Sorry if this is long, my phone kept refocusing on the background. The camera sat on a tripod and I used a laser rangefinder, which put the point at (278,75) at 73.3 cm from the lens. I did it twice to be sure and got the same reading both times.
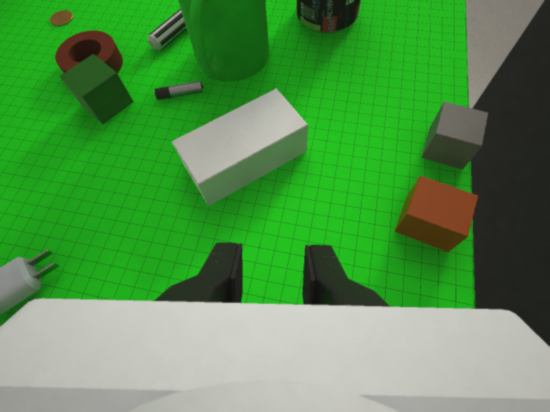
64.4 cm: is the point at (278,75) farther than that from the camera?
yes
